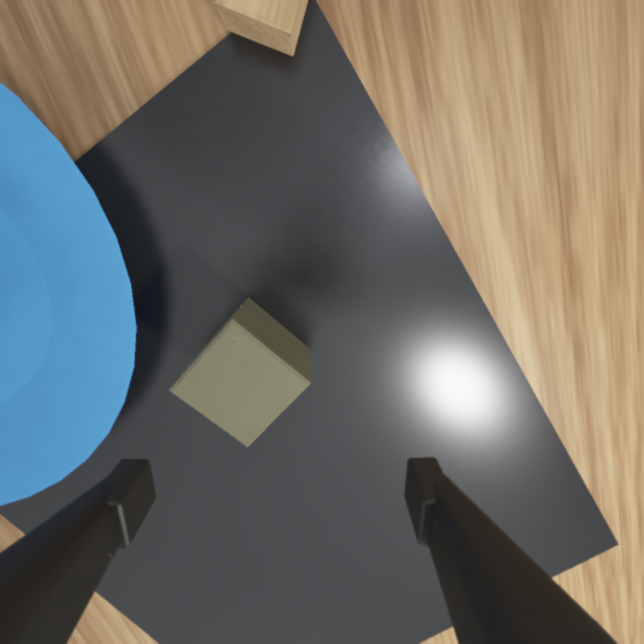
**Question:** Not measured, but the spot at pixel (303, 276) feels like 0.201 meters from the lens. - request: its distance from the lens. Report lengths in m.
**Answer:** about 0.193 meters

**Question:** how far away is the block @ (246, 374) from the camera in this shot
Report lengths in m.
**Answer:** about 0.159 meters

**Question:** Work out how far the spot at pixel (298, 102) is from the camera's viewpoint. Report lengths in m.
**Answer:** about 0.169 meters

